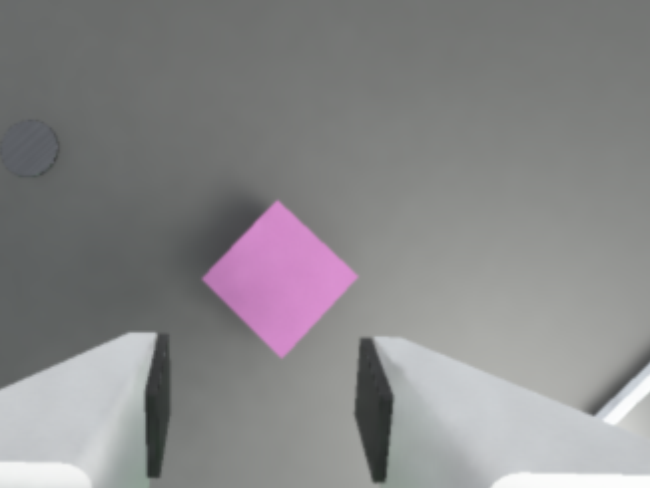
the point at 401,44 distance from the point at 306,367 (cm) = 11
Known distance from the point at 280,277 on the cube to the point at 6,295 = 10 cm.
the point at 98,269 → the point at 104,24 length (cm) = 9
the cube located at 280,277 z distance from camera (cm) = 18.8
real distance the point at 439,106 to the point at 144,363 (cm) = 16.6
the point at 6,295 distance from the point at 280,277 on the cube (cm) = 10
